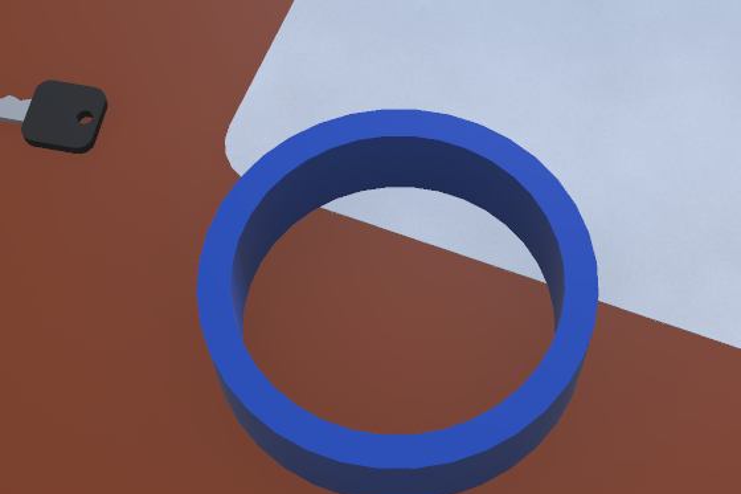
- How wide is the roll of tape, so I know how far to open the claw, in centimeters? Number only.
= 9
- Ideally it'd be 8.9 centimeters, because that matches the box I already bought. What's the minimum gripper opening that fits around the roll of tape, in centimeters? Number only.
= 9
